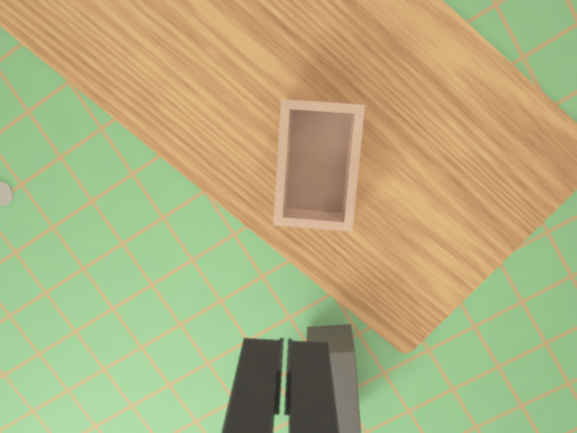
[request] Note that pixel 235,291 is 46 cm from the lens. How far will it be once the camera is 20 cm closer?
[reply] 26 cm
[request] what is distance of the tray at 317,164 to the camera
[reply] 42.3 cm
